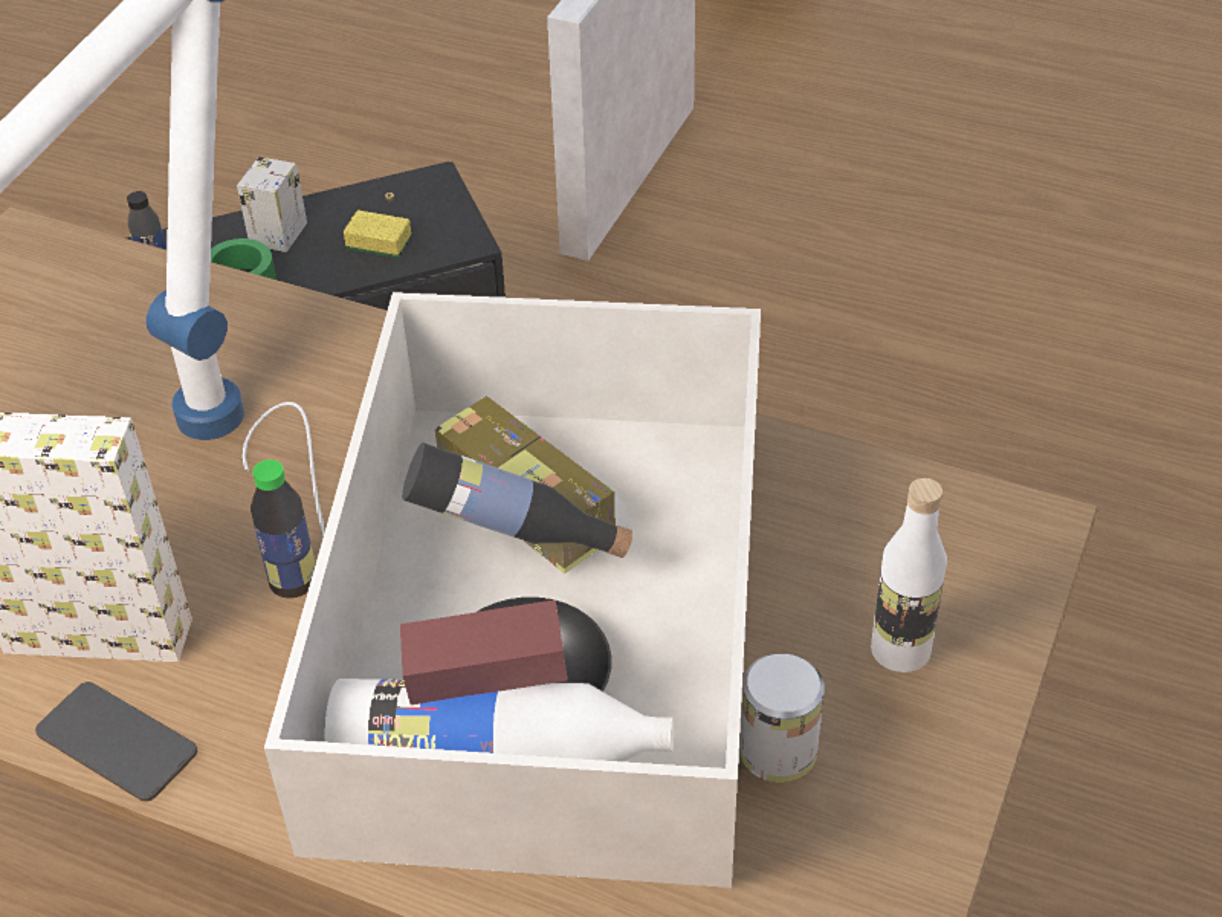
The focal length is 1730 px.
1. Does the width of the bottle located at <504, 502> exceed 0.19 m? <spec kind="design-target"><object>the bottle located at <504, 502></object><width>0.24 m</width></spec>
No
